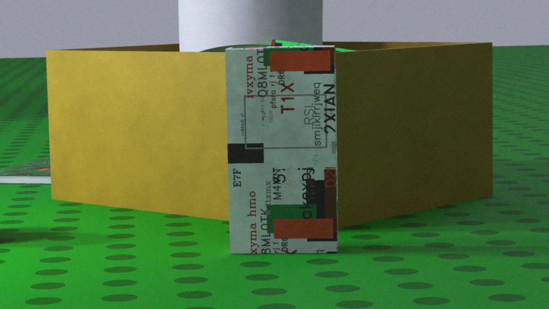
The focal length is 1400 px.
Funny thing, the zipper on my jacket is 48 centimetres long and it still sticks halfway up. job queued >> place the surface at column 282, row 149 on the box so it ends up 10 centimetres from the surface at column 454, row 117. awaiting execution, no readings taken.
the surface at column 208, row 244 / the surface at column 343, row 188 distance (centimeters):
16
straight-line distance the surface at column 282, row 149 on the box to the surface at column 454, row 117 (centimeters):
34
